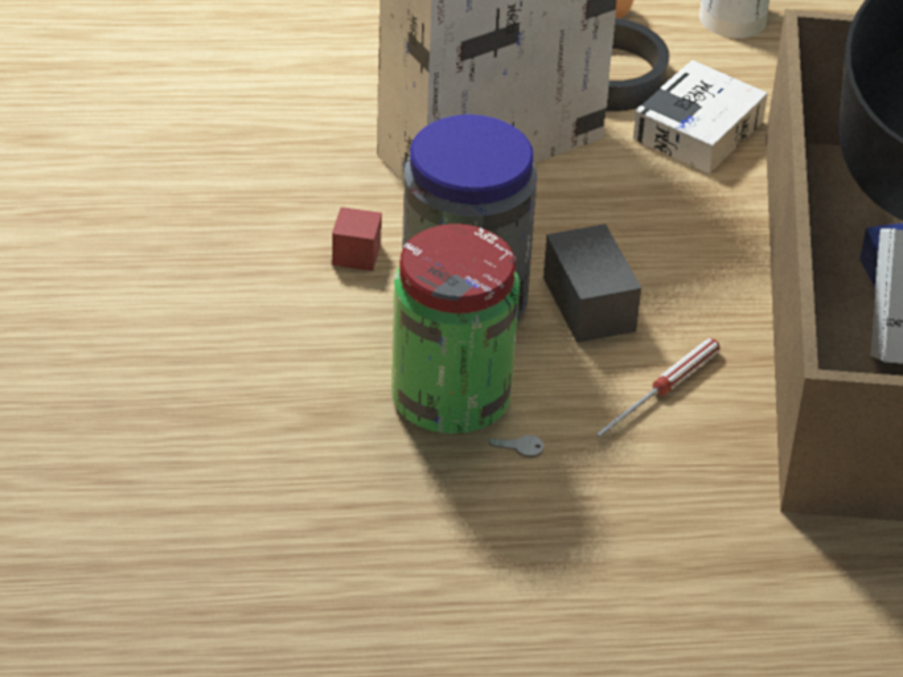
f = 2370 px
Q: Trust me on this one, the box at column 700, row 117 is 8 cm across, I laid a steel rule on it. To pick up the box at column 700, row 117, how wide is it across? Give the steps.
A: Physical span ≈ 8.0 cm (your figure)
There's nothing to calculate: the width is 8.0 cm.
